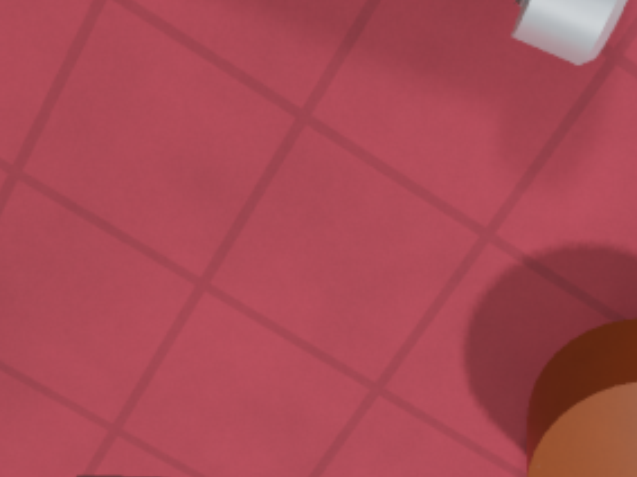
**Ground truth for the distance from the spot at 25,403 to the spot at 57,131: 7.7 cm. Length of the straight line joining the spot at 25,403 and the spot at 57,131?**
7.7 cm

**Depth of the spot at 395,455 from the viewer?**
27.9 cm

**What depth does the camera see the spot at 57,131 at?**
26.4 cm

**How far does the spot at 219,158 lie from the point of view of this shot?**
25.9 cm

